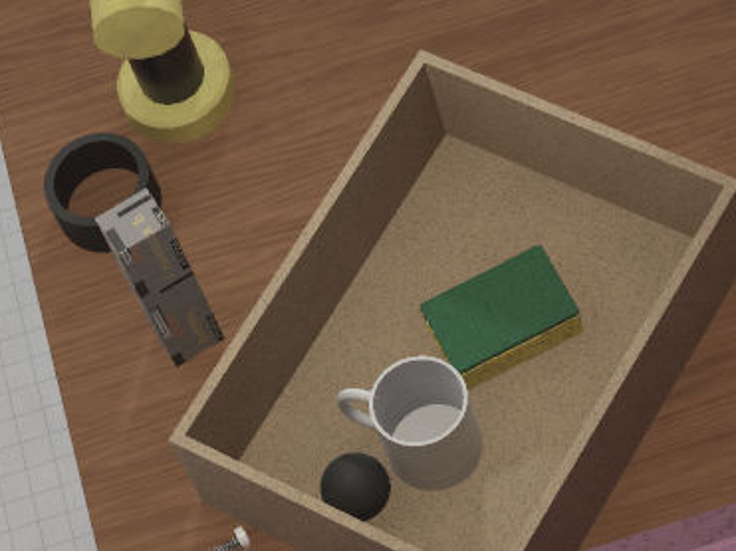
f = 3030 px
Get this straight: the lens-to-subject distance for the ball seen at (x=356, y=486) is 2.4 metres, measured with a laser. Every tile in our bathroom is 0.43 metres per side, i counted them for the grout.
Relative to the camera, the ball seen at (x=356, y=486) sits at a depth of 2.4 metres.
